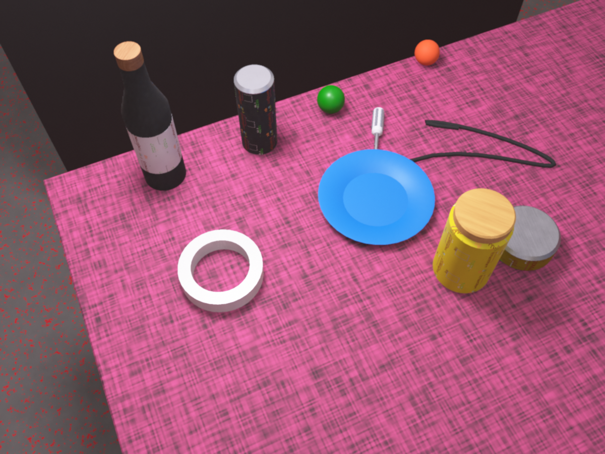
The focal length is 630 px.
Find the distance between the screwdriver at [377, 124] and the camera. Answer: 0.934 m.
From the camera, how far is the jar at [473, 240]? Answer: 0.699 m.
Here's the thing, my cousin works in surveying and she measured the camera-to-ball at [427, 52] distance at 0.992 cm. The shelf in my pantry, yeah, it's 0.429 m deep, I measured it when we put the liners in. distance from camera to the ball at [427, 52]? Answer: I think there's been a mix-up: it looks like 0.992 m, not 0.992 cm.
